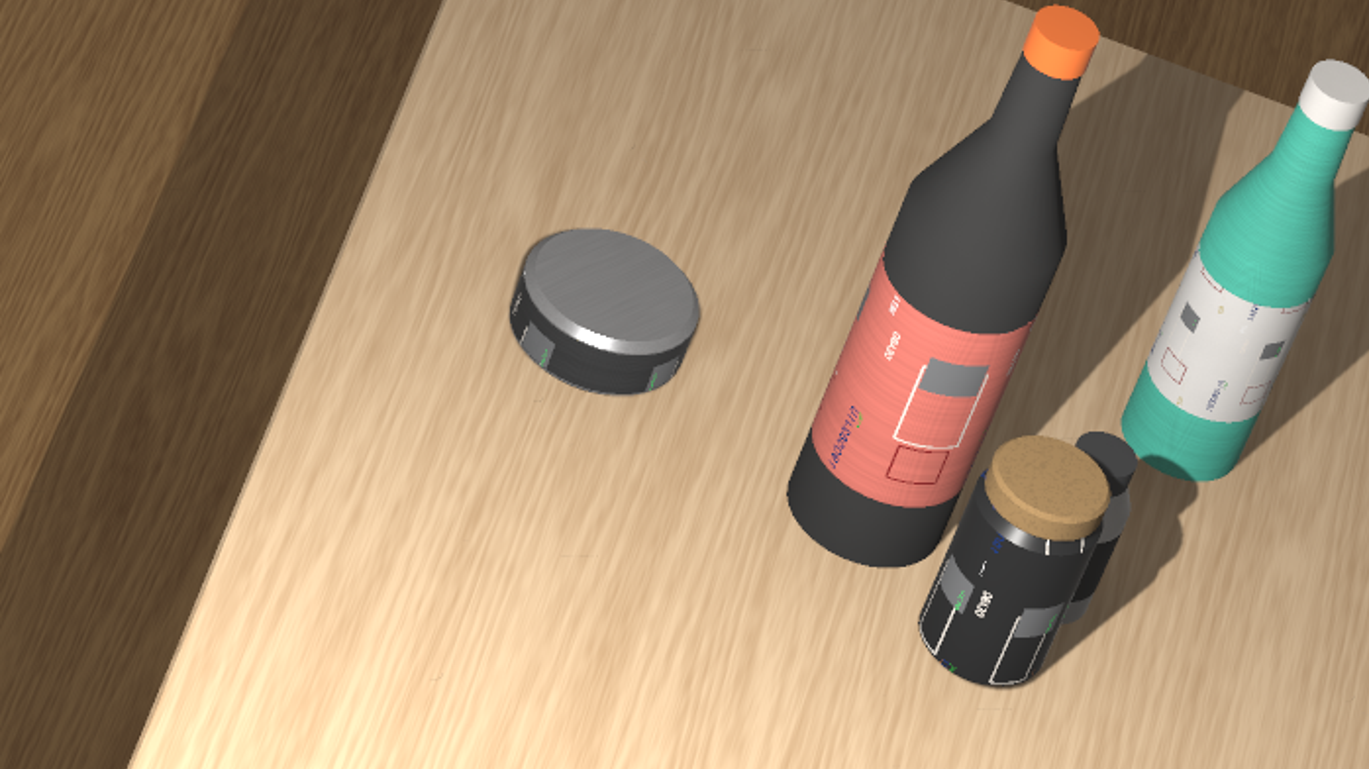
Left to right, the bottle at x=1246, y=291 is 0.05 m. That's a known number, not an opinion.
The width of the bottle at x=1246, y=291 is 0.05 m.
